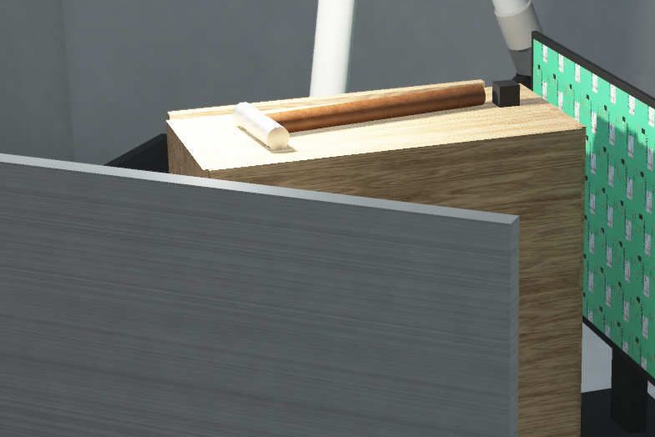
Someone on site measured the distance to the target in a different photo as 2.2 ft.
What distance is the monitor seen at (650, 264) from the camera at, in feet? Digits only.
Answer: 7.2
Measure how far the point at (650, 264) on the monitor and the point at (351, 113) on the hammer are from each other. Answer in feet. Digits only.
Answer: 1.4
